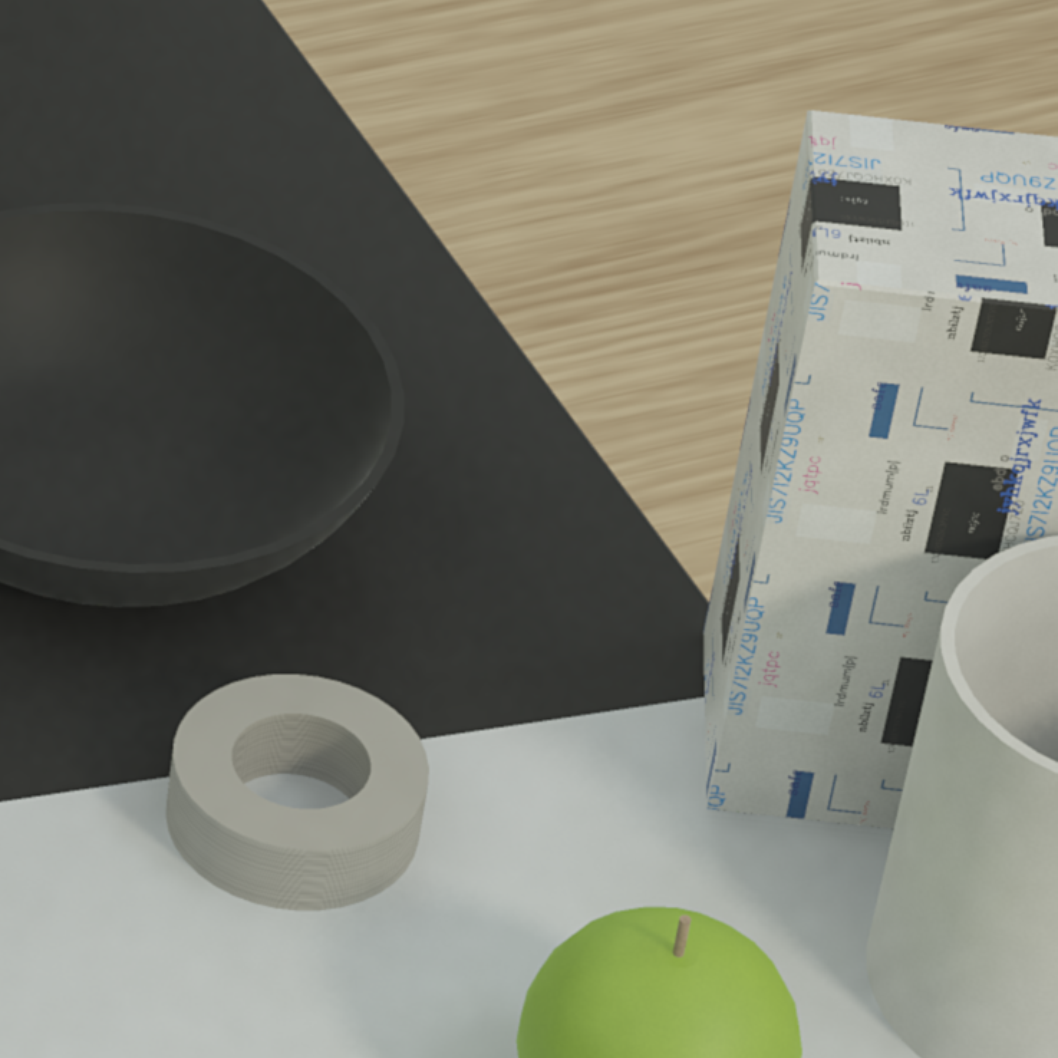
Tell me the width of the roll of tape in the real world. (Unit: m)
My estimate is 0.06 m.
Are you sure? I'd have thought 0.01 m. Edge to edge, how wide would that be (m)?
0.06 m or so.
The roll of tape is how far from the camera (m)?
That's 1.38 m.
